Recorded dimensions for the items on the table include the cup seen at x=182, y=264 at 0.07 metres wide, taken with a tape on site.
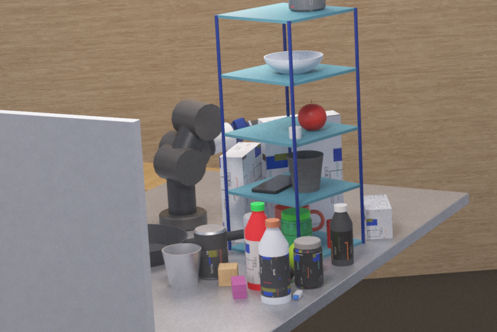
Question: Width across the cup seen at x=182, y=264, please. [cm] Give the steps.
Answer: True span ≈ 7.0 cm (your figure)
No estimate is needed, so the answer is 7.0 cm.
